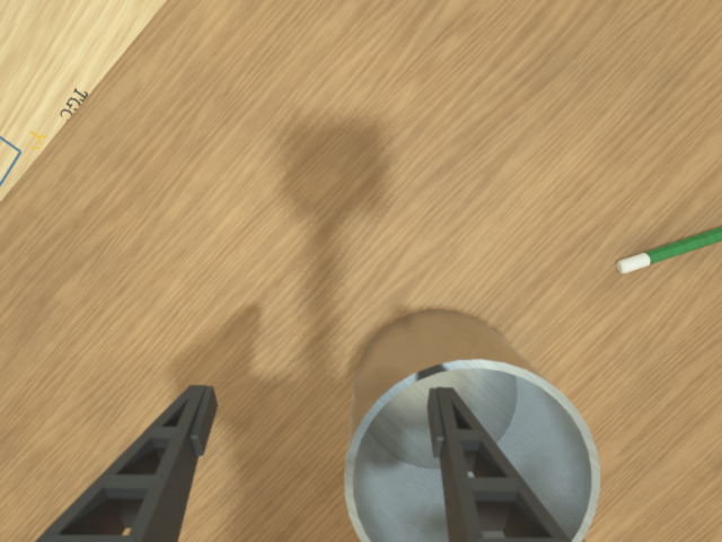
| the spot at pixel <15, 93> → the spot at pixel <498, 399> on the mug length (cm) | 30 |
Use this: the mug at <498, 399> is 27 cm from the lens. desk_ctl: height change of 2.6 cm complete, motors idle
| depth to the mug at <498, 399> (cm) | 27 |
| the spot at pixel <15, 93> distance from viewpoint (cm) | 26 |
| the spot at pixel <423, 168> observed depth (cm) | 26 |
